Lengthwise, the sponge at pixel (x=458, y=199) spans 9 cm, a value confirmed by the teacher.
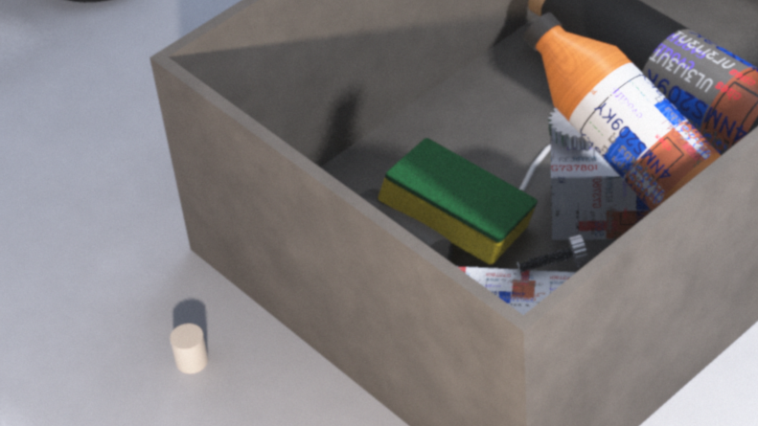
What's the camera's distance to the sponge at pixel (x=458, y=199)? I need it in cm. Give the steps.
Actual span ≈ 9.0 cm, as given
Edges: (395, 164), (519, 235)
Span in the image = sqrt((519 - 395)^2 + (235 - 164)^2) = 143 px
Focal length ≈ 1880 px
Depth = focal length * actual span / span in the image = 1880 * 9.0 / 143 = 118.3 cm
